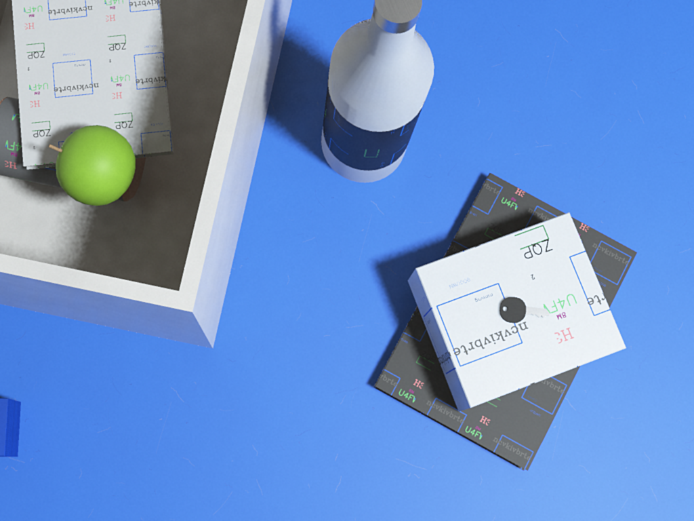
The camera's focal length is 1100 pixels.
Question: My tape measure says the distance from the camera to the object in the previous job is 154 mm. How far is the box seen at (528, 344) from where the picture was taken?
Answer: 884 mm

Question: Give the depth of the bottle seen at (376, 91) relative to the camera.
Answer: 778 mm

